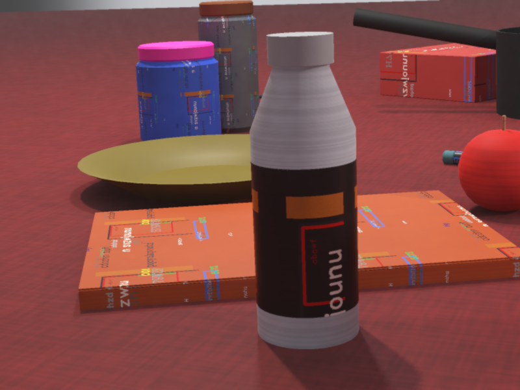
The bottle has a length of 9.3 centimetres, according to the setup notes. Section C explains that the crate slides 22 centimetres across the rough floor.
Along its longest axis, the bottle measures 9.3 centimetres.
